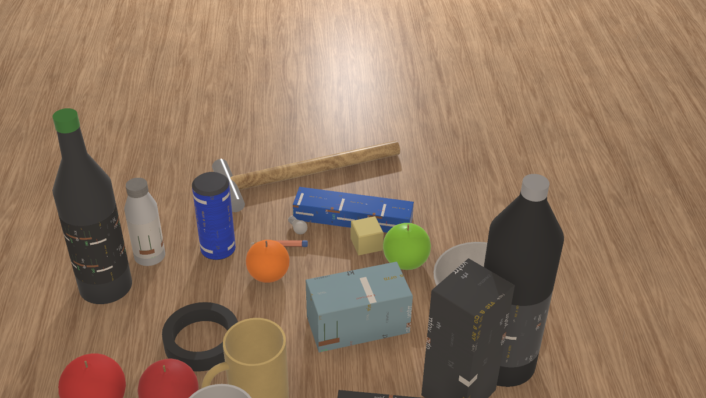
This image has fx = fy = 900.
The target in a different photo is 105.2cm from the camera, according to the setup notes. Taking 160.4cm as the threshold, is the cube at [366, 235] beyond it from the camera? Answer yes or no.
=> No
